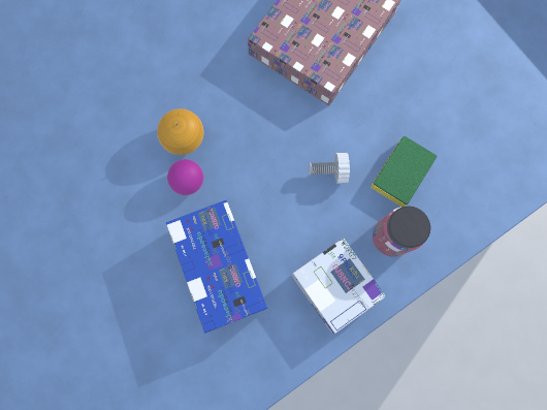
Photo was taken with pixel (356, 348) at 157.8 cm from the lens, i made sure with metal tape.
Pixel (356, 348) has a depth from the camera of 157.8 cm.
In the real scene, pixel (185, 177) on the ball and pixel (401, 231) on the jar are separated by 36.1 cm, point to point.
